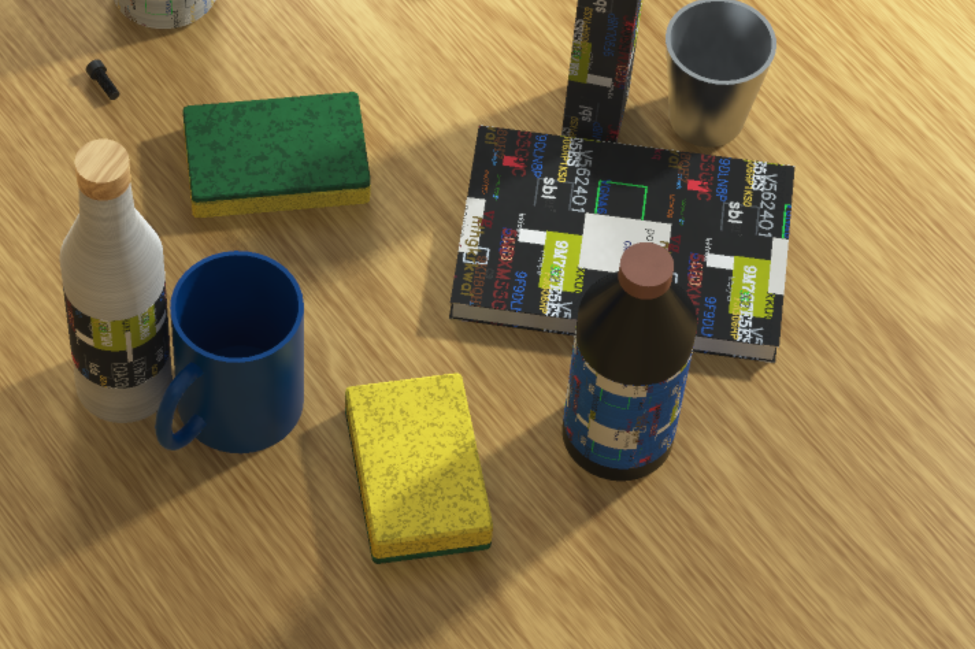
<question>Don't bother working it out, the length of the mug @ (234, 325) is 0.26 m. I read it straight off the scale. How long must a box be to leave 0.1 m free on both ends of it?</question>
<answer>0.46 m</answer>
